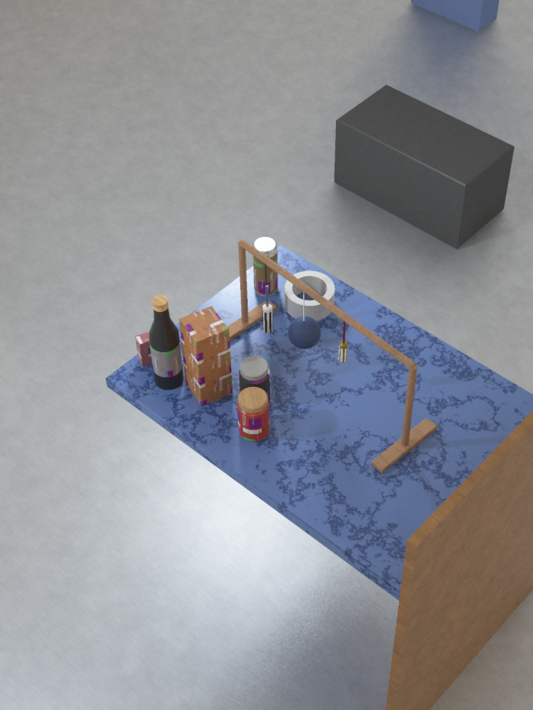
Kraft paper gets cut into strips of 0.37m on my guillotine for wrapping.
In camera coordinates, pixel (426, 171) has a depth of 3.54m.
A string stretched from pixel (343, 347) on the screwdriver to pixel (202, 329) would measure 0.27m.
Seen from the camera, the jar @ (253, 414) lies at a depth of 2.28m.
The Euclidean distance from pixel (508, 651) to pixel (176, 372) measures 1.03m.
